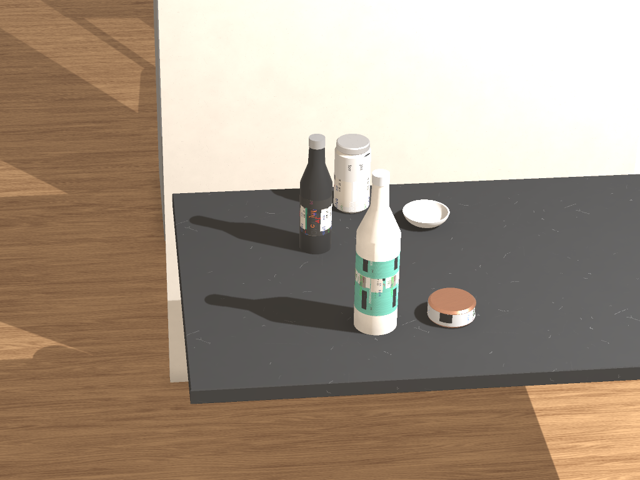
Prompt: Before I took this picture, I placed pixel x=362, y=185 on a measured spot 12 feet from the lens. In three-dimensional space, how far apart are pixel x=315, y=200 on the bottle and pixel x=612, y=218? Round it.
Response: 2 feet

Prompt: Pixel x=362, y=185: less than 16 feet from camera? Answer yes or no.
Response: Yes.

